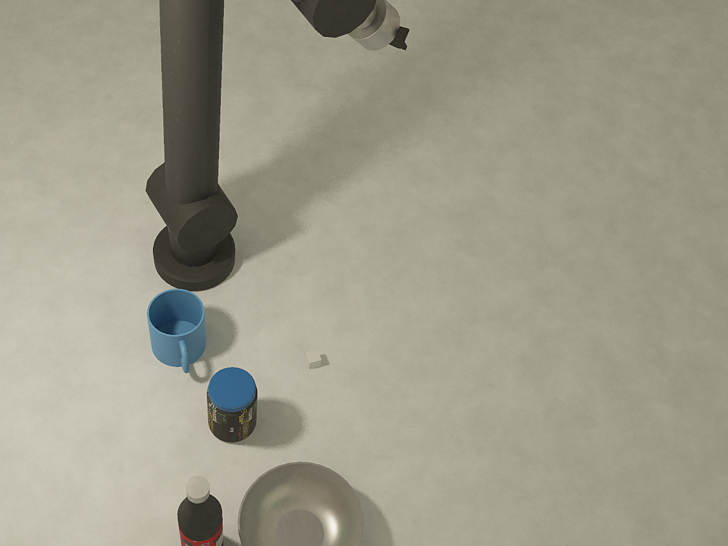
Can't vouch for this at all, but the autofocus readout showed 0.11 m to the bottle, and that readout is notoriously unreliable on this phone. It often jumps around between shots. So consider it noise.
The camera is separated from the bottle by 1.23 m.
